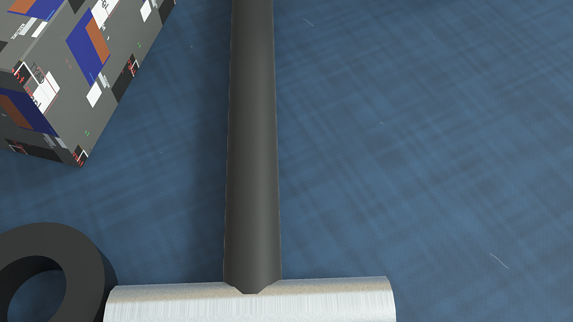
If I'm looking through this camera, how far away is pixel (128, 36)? approximately 10.1 inches
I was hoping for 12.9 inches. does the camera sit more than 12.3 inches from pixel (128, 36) no
